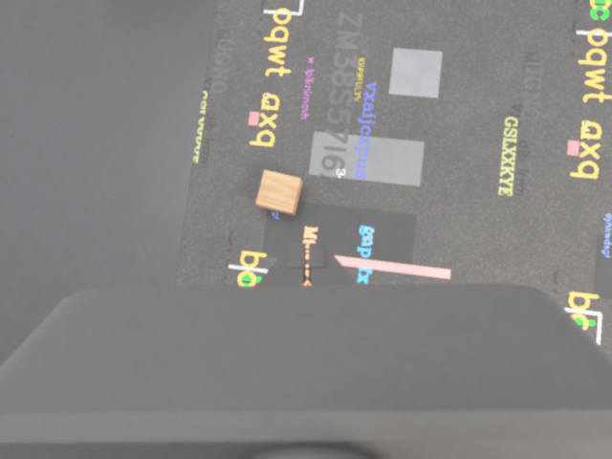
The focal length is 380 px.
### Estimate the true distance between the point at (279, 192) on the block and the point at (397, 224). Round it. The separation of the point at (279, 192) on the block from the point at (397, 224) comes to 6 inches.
6 inches

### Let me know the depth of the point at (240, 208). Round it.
19 inches

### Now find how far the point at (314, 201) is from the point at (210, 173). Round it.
6 inches

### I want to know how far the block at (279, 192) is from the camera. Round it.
18 inches

